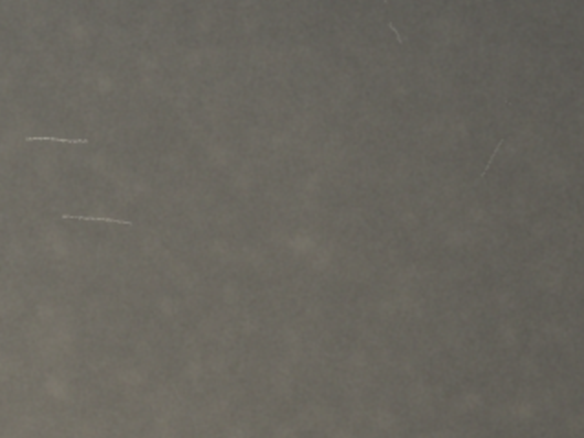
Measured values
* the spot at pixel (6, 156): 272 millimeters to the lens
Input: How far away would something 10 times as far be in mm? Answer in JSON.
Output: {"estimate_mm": 2720}
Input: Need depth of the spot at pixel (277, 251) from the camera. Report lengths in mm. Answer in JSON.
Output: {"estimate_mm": 267}
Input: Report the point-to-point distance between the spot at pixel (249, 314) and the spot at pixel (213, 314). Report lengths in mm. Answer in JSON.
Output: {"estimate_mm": 9}
